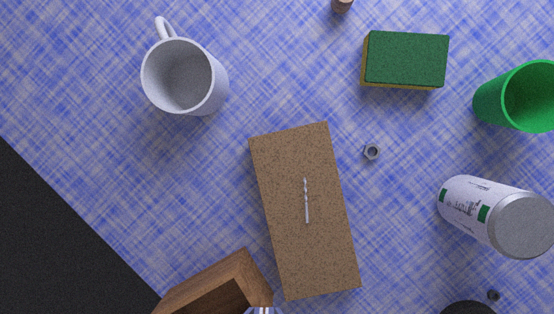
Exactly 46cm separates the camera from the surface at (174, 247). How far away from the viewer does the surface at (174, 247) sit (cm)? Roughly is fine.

46cm

